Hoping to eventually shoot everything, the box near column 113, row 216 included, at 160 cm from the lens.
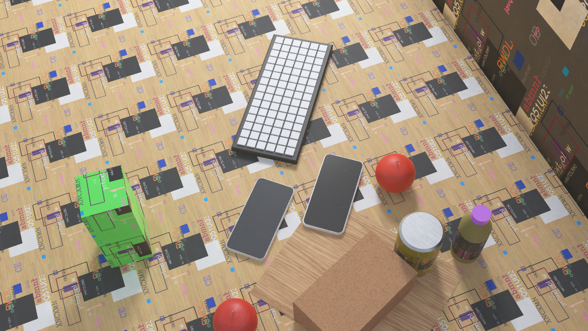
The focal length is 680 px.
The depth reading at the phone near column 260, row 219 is 123 cm.
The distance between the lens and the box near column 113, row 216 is 105.7 cm.
